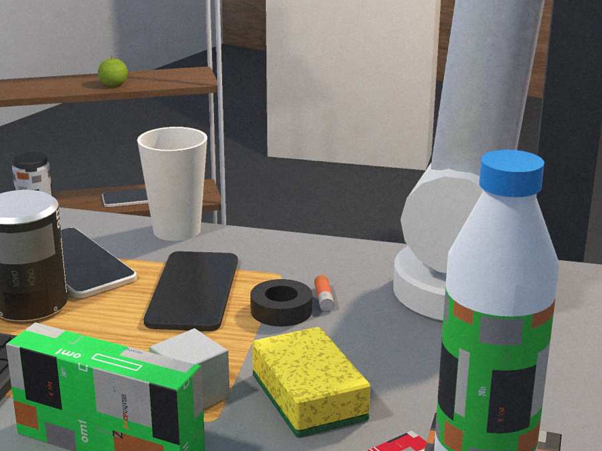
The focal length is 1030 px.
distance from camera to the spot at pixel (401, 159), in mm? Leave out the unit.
3481
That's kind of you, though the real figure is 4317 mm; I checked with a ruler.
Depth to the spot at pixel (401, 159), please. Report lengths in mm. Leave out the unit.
4317
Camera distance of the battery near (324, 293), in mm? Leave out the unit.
1243
